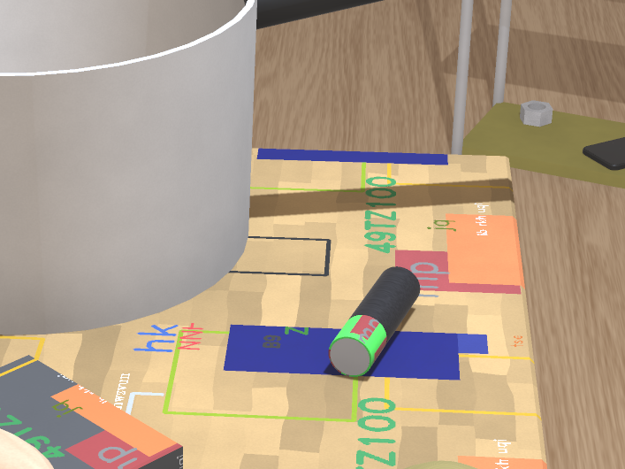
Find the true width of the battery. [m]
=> 0.018 m
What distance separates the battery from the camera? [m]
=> 0.739 m
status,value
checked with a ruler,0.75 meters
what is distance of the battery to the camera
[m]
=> 0.75 m
